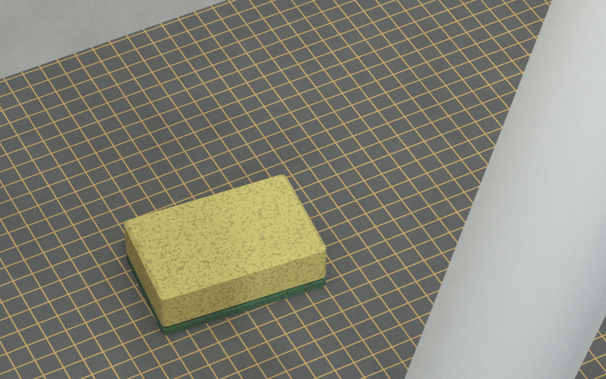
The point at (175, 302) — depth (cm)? 119.2 cm
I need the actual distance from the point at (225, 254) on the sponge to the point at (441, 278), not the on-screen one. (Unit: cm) 11.9 cm
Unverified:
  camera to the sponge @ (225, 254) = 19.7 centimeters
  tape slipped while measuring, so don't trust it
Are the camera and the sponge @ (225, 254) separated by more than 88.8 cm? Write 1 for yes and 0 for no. 1
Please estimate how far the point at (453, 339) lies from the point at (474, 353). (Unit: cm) 0.9 cm
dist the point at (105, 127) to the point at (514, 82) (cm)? 23.7 cm
